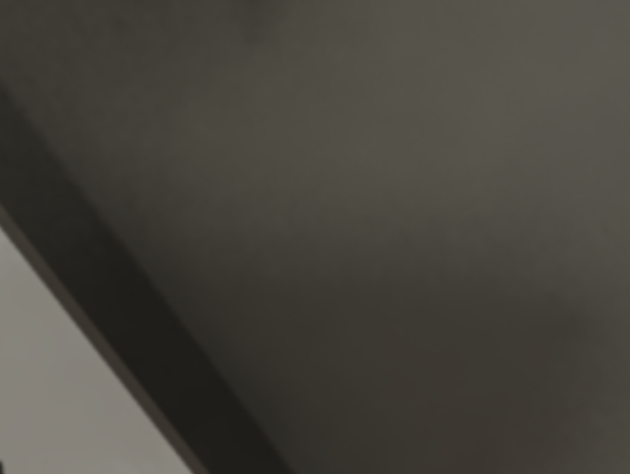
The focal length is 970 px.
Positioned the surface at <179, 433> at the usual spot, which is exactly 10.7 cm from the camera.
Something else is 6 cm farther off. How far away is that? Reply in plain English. That would be 16.7 cm.
